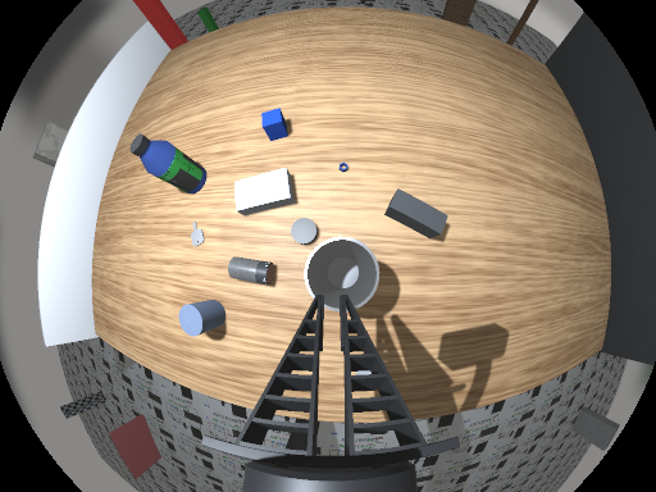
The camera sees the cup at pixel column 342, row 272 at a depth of 302 millimeters.
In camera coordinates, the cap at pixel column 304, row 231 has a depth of 305 millimeters.
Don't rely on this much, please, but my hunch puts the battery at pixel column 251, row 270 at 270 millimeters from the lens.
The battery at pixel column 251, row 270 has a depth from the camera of 284 millimeters.
